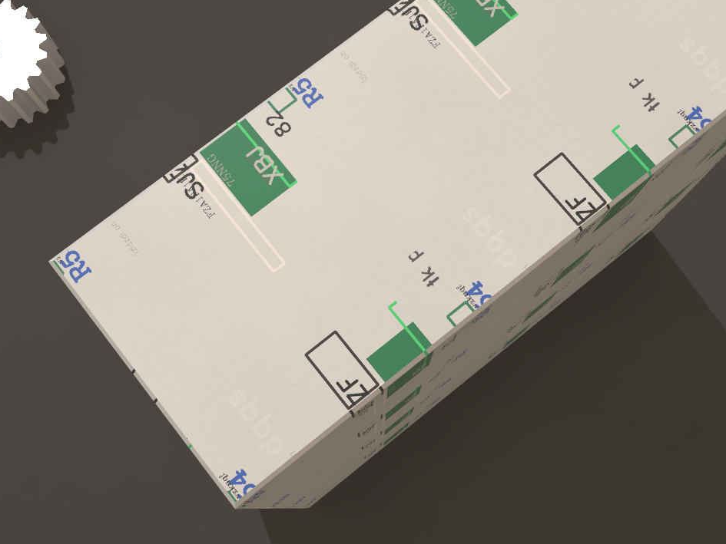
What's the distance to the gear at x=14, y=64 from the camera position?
Approximately 39.1 centimetres
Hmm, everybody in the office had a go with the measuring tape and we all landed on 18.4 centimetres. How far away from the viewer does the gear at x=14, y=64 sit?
18.4 centimetres
